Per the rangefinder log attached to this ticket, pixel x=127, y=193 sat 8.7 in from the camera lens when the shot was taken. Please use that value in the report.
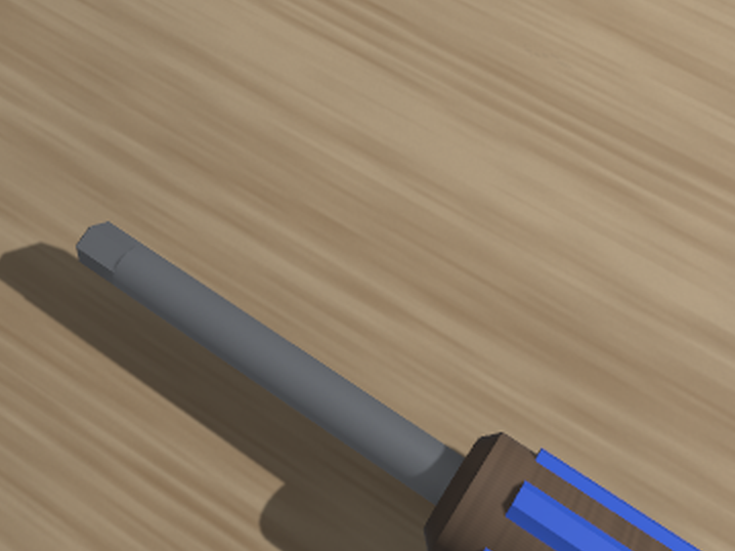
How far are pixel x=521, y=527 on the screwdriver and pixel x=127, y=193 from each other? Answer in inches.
5.2

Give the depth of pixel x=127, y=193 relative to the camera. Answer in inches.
8.7

